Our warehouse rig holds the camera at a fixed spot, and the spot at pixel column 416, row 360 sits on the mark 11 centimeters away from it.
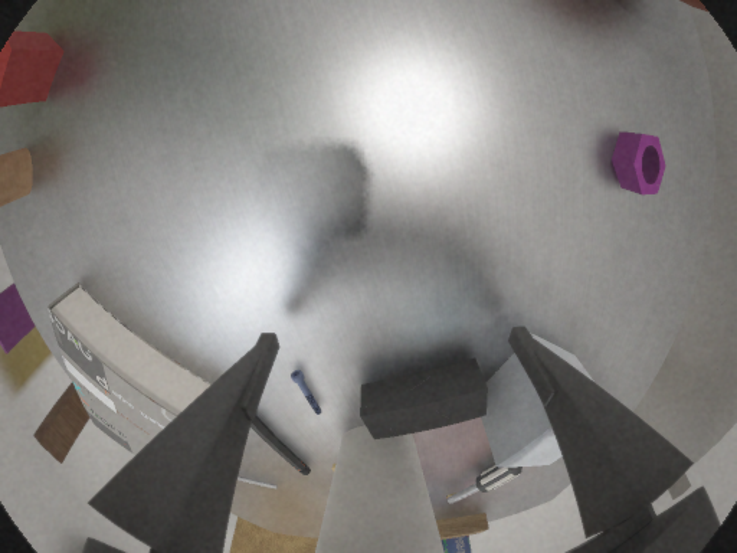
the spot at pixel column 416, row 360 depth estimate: 11 centimeters
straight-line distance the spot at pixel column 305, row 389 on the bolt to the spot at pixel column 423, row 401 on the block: 5 centimeters
